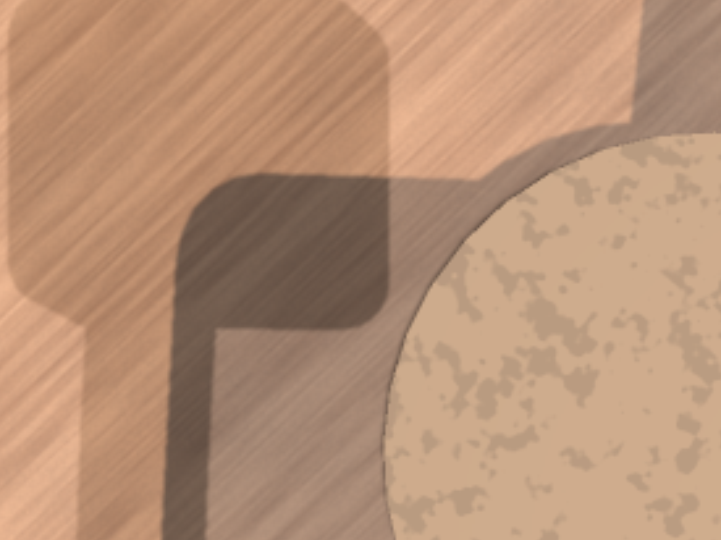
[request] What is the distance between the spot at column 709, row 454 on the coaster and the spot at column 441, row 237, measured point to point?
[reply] approximately 0.049 metres
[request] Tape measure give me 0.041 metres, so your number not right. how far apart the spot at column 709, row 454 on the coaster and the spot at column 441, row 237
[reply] 0.041 metres
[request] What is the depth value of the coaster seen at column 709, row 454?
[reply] approximately 0.157 metres
